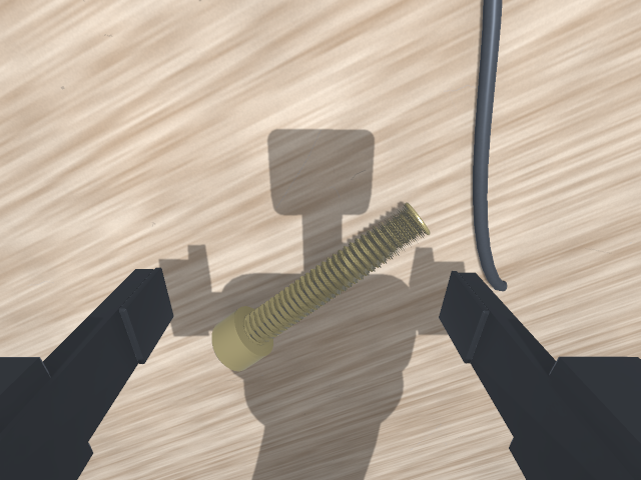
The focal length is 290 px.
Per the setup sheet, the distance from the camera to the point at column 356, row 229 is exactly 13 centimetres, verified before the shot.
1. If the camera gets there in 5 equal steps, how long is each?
Going by the figure you gave, it's 2.6 centimetres.
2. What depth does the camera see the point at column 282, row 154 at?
Depth: 11.5 centimetres.
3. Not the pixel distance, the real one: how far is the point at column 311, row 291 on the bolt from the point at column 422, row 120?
I get 8 centimetres.
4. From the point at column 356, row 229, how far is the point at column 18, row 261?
I get 15.1 centimetres.
